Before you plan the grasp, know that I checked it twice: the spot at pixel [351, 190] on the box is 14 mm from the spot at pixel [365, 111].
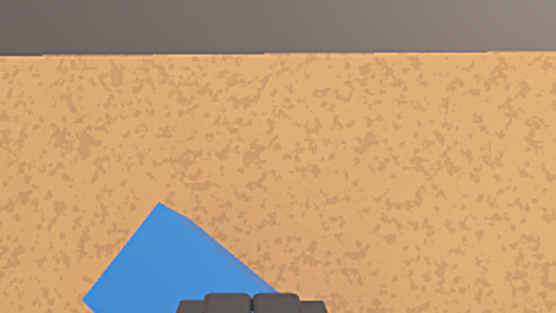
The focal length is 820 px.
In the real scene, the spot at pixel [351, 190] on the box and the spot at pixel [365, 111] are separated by 14 mm, point to point.
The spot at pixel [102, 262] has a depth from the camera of 146 mm.
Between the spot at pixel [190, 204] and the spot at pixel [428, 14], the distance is 61 mm.
